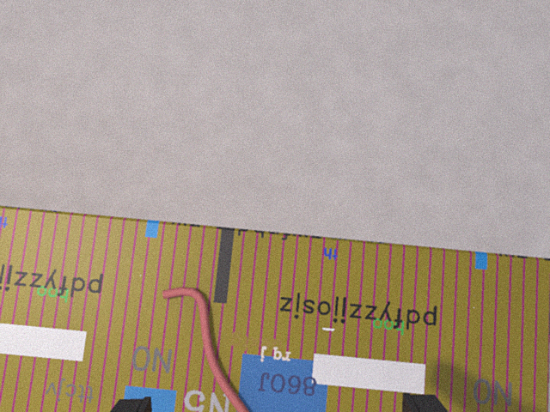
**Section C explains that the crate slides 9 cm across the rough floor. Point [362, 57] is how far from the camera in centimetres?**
101.9

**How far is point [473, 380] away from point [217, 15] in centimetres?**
97.1

